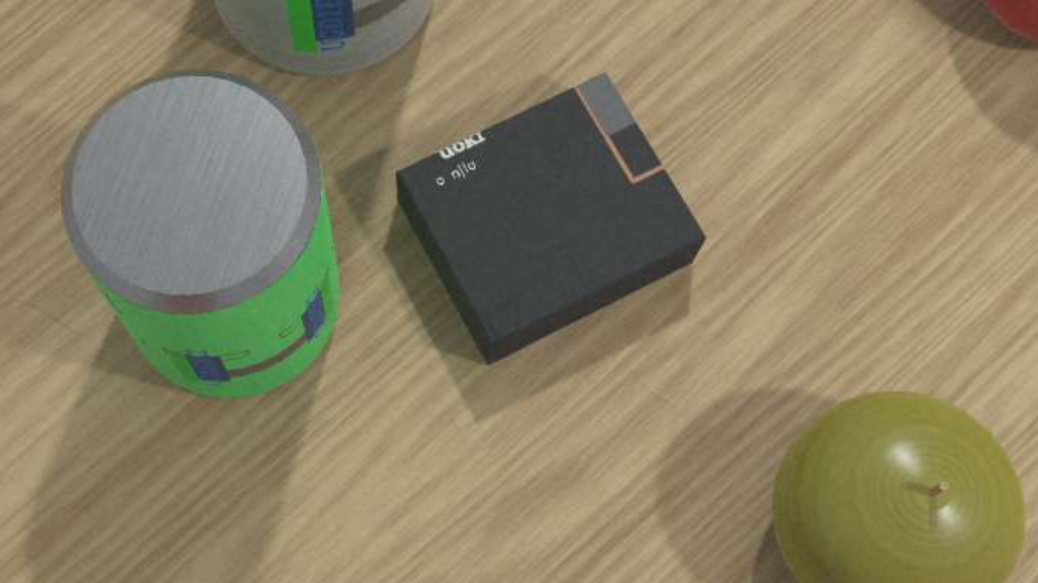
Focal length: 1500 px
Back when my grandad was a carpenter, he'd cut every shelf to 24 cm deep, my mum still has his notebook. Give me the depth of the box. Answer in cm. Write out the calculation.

True span ≈ 8.4 cm
Edge pixels: (436, 271), (658, 160)
Apparent span = √((658 - 436)² + (271 - 160)²) = 248 px
Depth = focal length × true span / apparent span = 1500 × 8.4 / 248 = 50.8 cm
